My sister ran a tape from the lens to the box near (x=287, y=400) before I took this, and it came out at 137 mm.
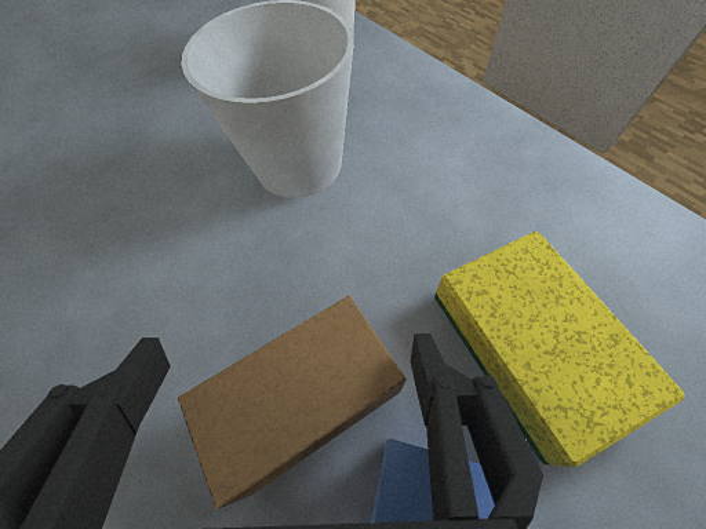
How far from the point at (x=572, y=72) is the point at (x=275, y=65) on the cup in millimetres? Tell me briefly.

Straight line: 1217 mm.

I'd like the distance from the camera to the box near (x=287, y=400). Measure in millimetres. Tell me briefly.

137 mm, as you mentioned.

